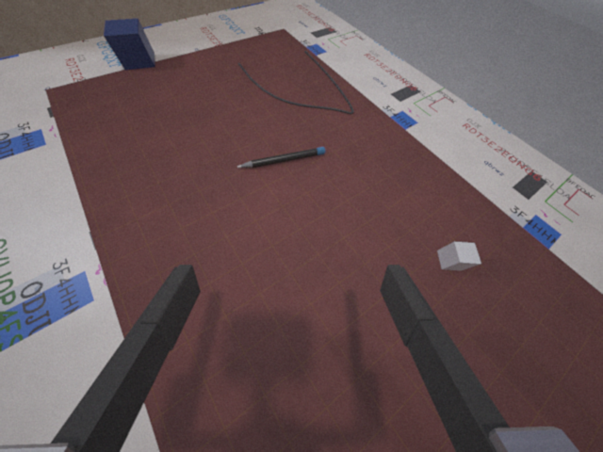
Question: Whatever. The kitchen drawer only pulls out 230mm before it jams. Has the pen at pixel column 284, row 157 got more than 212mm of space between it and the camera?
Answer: yes

